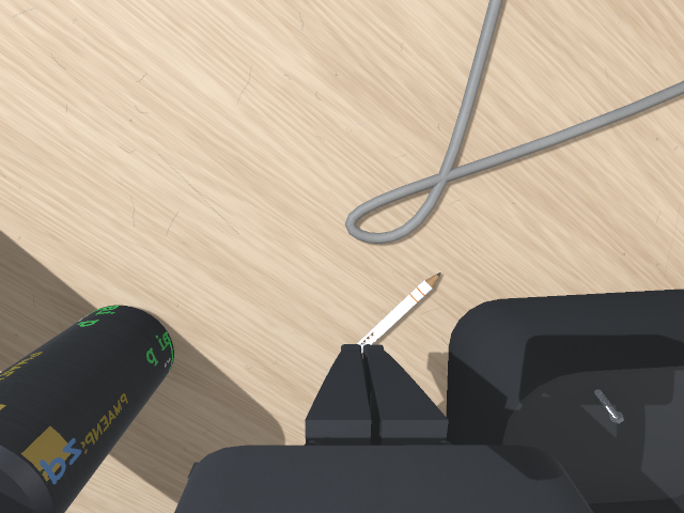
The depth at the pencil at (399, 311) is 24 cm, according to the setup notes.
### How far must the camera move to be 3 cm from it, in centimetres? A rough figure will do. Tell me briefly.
That would be 21 cm.

